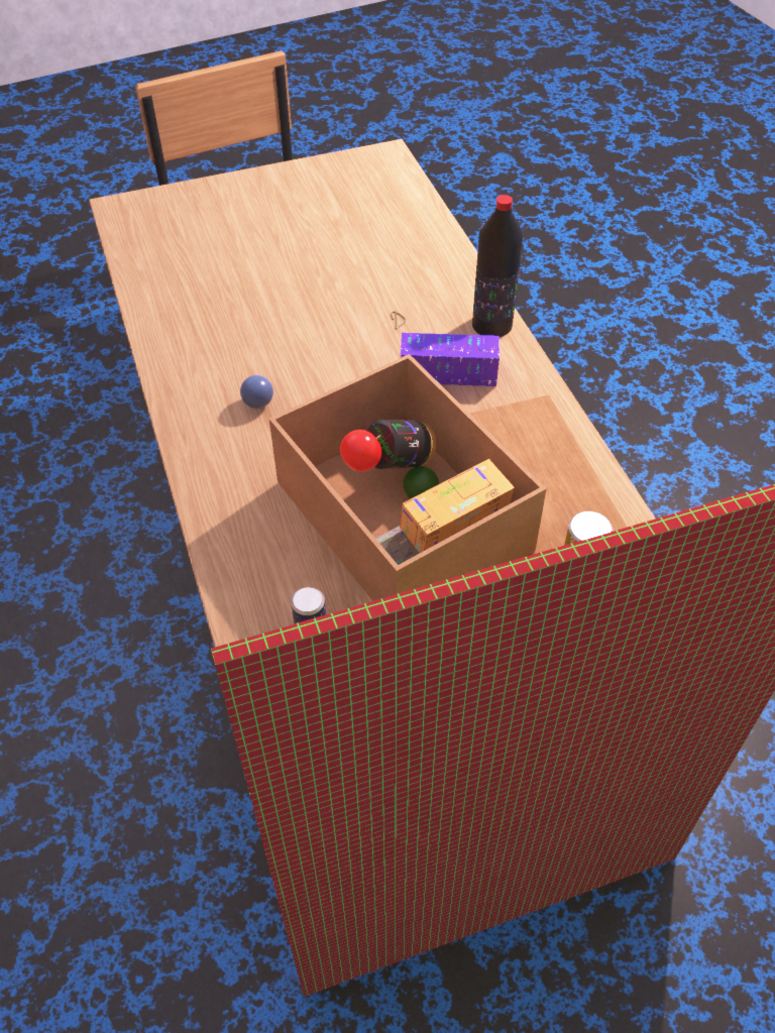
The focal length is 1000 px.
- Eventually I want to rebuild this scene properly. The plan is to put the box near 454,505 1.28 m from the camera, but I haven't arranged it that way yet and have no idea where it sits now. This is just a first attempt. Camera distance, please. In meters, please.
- 1.65 m
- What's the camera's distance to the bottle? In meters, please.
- 2.03 m
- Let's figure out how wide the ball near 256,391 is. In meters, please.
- 0.06 m
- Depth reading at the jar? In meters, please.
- 1.76 m
